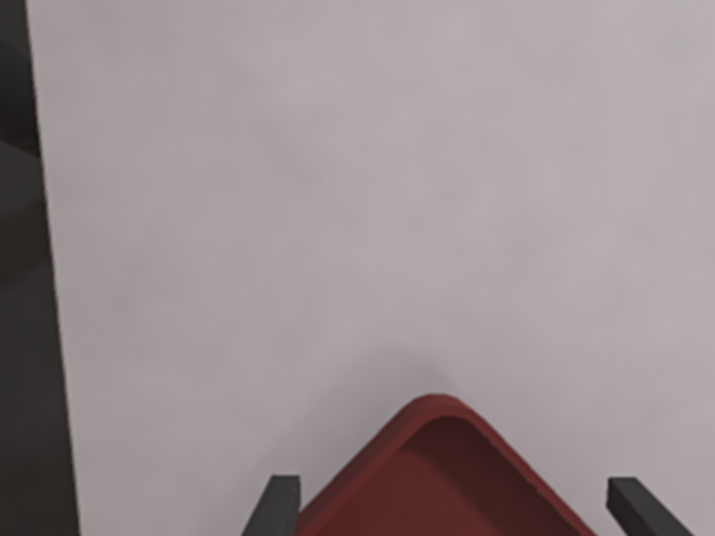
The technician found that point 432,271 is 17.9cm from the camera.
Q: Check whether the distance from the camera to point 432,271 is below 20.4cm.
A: Yes.
